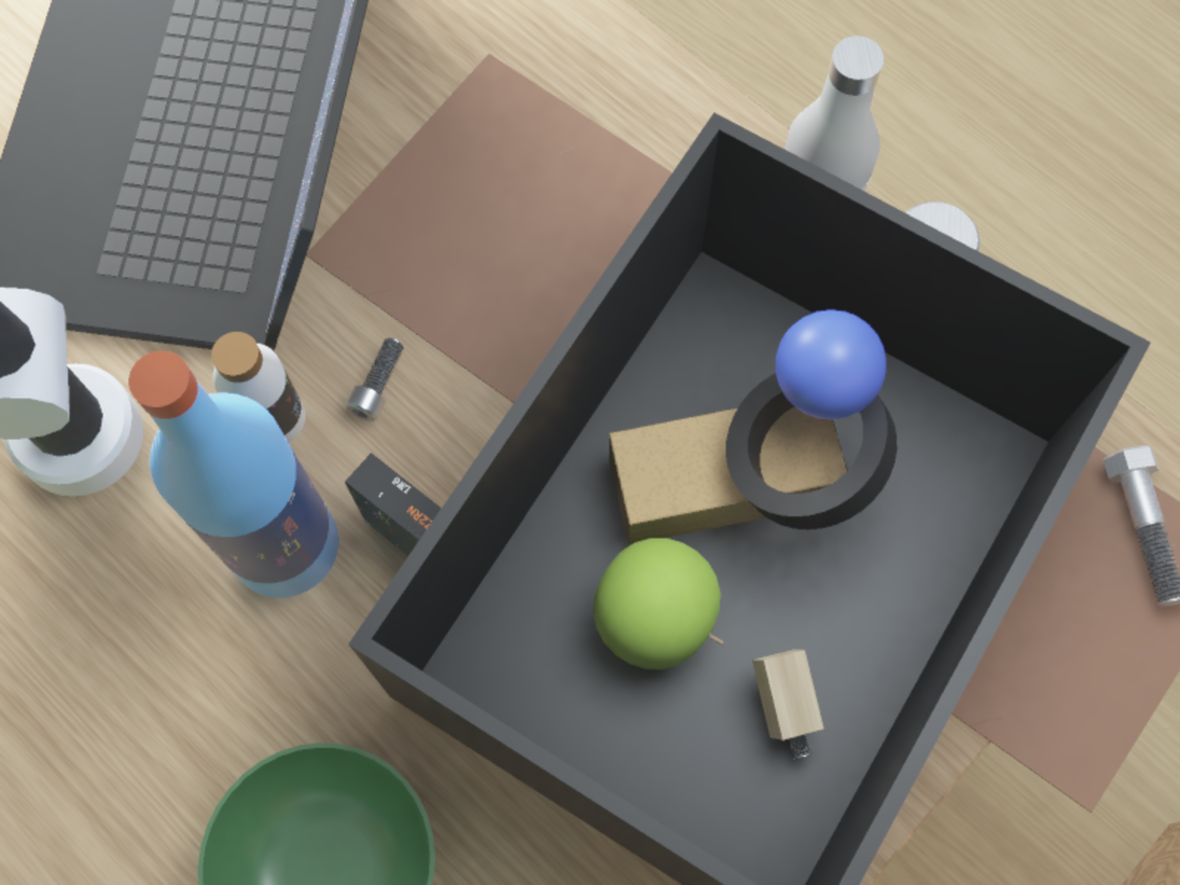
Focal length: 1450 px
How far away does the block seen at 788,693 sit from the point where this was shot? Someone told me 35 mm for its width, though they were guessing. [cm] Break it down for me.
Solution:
True size ≈ 3.3 cm
Opposite edges: (761, 701), (813, 688)
Size in the image = √((813 - 761)² + (701 - 688)²) = 54 px
Distance = focal length × true size / size in the image = 1450 × 3.3 / 54 = 88.6 cm
